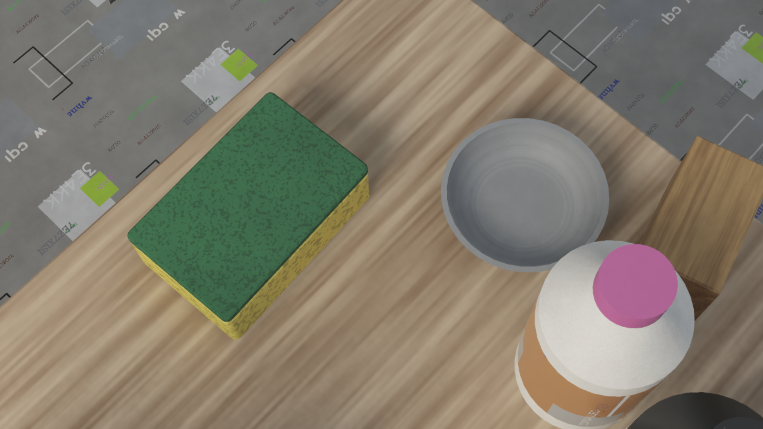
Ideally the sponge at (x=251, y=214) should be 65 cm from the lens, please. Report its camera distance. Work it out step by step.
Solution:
Real size: about 7.6 cm
Opposite edges: (198, 161), (308, 263)
Size in the image = sqrt((308 - 198)^2 + (263 - 161)^2) = 150 px
Focal length: about 1060 px
Distance = focal length * real size / size in the image = 1060 * 7.6 / 150 = 53.7 cm
